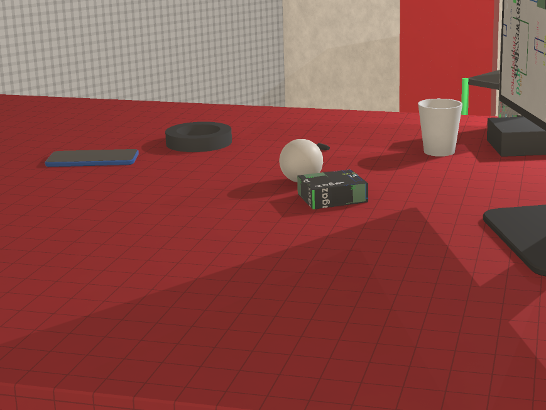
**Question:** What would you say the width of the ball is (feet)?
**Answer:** Roughly 0.2 feet.

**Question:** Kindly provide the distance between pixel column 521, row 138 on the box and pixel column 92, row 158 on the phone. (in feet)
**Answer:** The distance is about 2.3 feet.

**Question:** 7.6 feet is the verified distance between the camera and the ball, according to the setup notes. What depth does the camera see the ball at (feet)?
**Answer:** 7.6 feet from the camera.

